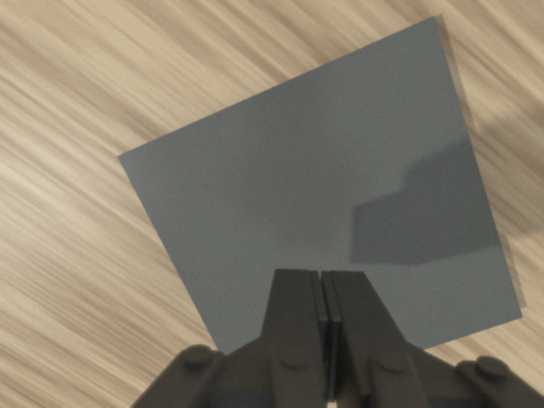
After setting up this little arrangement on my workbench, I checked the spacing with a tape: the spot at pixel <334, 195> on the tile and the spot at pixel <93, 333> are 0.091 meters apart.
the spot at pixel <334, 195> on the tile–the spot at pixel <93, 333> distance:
0.091 meters
